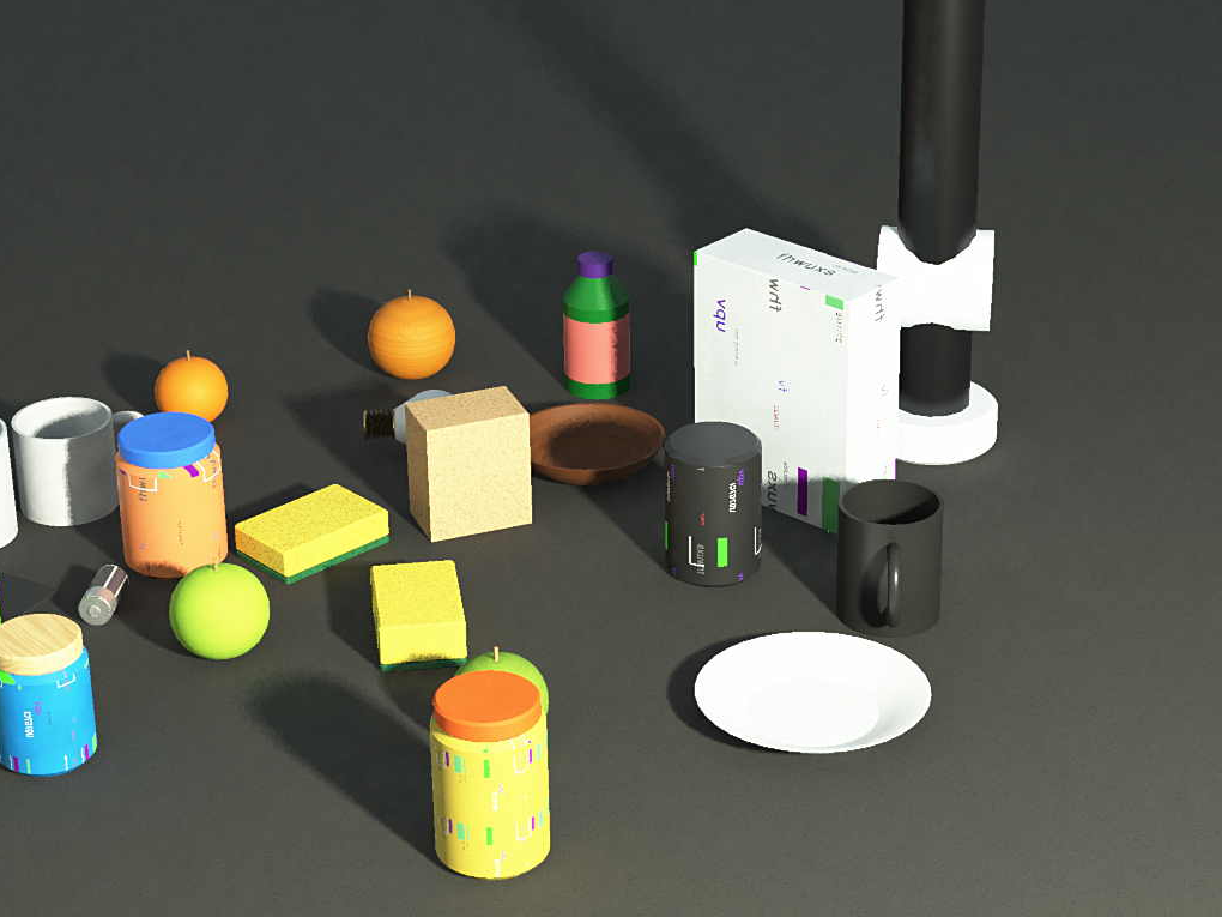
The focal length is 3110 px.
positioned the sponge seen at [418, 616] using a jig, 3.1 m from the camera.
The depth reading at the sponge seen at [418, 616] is 3.1 m.
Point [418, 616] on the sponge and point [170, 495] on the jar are 0.32 m apart.
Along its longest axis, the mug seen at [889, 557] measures 0.16 m.
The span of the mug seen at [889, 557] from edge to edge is 0.1 m.
